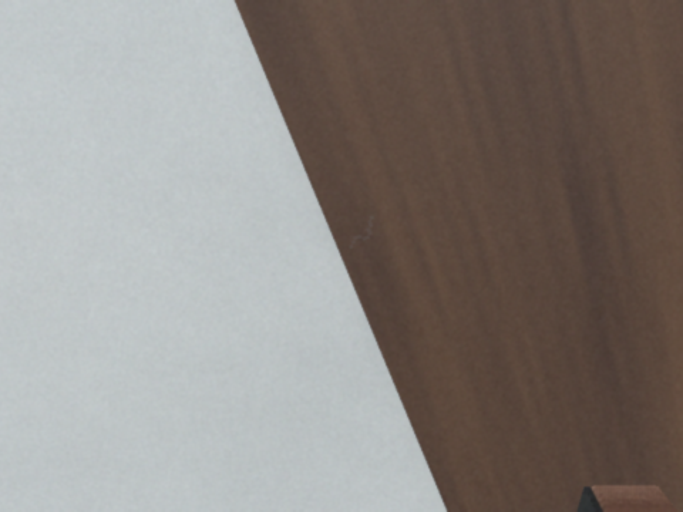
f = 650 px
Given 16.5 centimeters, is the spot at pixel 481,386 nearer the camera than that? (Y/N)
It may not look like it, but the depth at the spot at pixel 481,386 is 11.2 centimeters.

Y

